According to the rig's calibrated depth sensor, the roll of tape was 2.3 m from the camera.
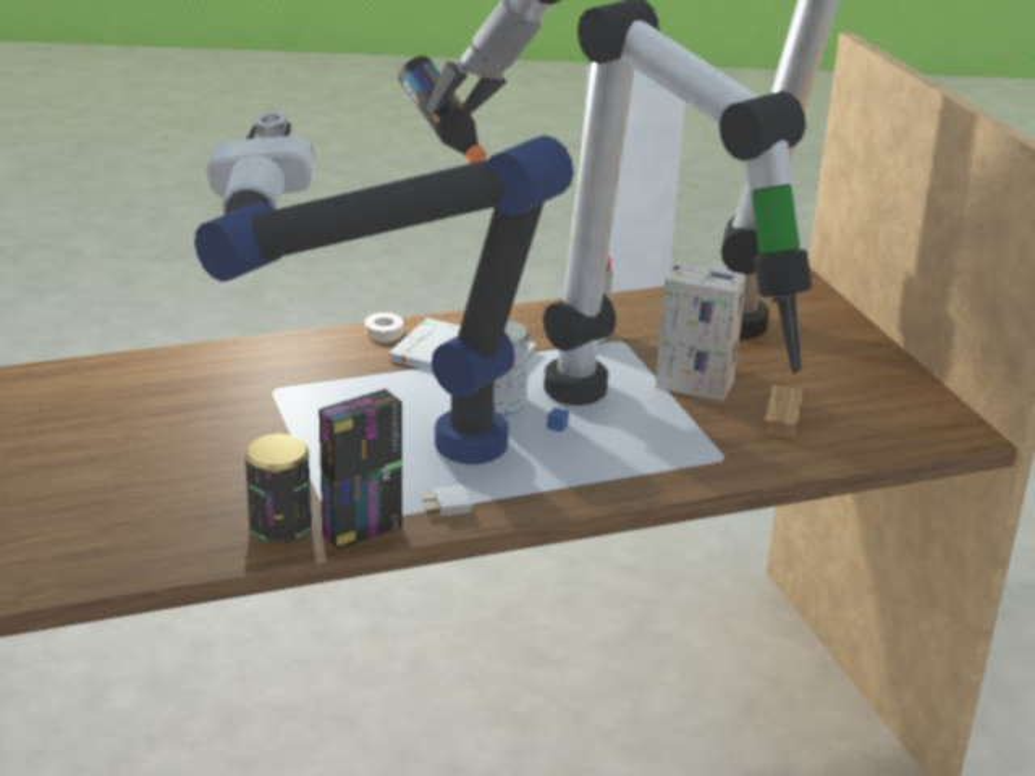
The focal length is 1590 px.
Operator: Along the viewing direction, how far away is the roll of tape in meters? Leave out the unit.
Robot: 2.3
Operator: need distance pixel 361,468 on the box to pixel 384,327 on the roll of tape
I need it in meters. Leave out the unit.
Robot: 0.52
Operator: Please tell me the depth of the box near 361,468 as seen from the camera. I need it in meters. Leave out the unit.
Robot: 1.81
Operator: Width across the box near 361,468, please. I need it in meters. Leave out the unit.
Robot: 0.1
